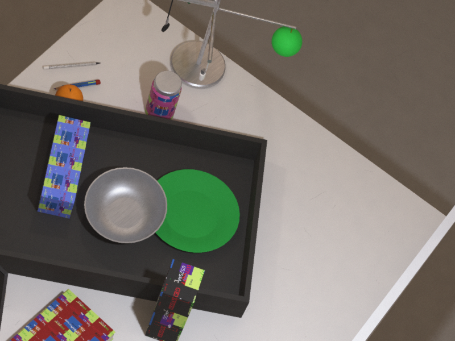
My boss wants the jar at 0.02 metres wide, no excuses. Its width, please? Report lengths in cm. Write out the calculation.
Depth ≈ 278.2 cm
Edge pixels: (150, 90), (178, 98)
Span in the image = √((178 − 150)² + (98 − 90)²) = 29 px
Focal length ≈ 1280 px
Real span = depth × span in the image ÷ focal length = 278.2 × 29 ÷ 1280 = 6.3 cm
